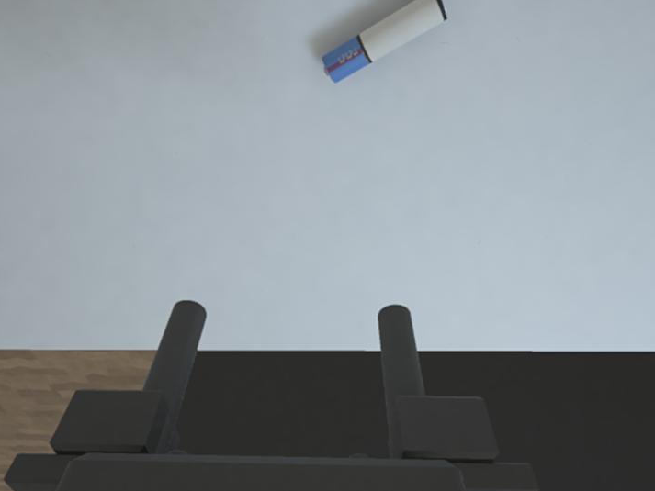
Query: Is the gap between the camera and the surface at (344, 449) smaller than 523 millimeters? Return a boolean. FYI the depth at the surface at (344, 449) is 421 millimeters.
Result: true
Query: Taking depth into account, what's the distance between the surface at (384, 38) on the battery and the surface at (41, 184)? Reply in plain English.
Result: Taking depth into account, the surface at (384, 38) on the battery and the surface at (41, 184) are 125 millimeters apart.
